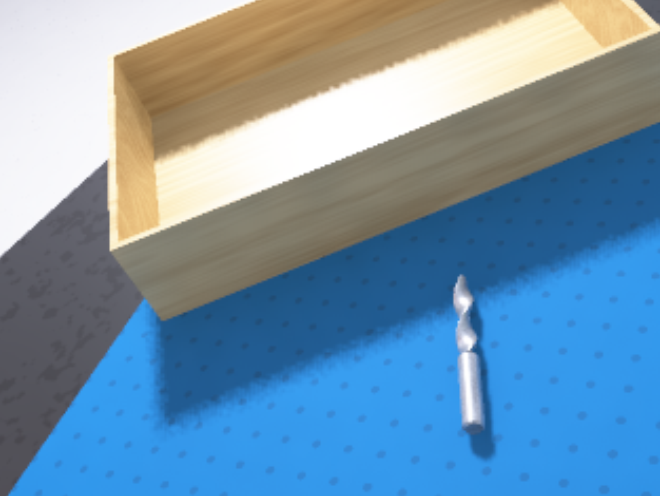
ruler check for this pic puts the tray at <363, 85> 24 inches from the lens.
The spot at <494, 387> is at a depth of 15.4 inches.
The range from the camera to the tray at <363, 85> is 24 inches.
